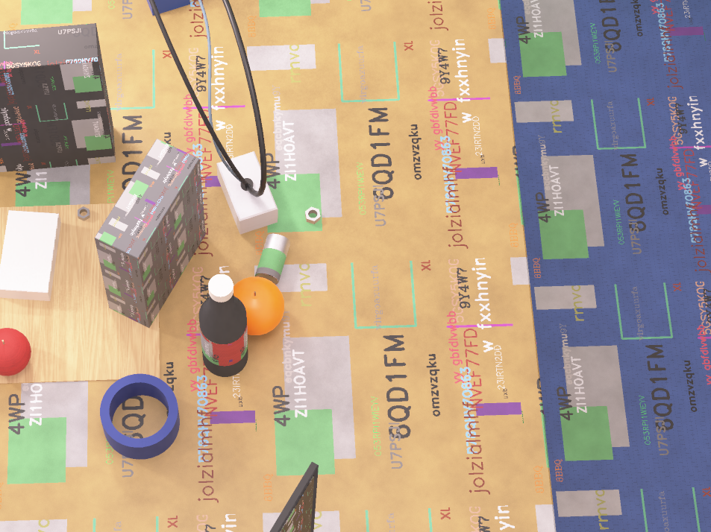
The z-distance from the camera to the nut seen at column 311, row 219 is 8 feet.
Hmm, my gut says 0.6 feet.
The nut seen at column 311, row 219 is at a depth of 8 feet.
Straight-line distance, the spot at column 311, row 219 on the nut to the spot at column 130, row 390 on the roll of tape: 1.1 feet.
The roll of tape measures 0.3 feet across.
